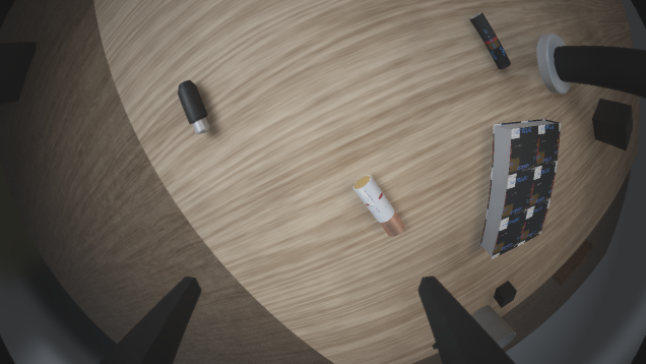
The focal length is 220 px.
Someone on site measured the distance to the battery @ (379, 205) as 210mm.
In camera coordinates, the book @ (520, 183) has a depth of 197mm.
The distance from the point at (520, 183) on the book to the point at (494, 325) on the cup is 305mm.
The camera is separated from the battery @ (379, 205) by 210mm.
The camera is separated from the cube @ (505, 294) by 291mm.
